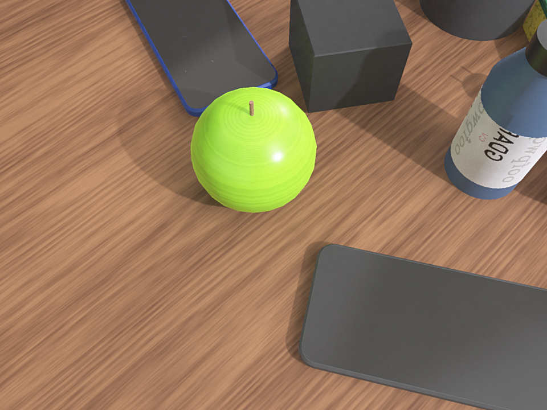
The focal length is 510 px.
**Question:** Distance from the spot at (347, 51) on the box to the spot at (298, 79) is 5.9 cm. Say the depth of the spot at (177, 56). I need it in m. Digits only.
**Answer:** 0.336

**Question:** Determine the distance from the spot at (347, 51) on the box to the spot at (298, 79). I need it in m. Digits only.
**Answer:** 0.059

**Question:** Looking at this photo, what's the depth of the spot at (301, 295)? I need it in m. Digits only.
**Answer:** 0.266

